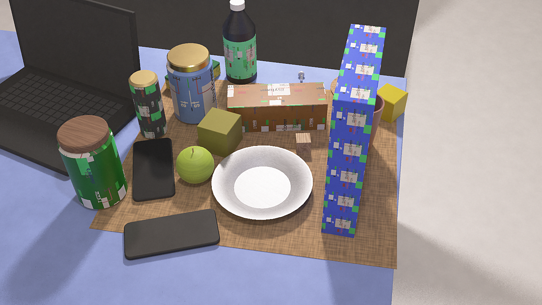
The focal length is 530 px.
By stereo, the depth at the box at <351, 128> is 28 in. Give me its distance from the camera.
28 in.
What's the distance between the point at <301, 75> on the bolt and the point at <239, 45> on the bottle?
About 6.4 in.
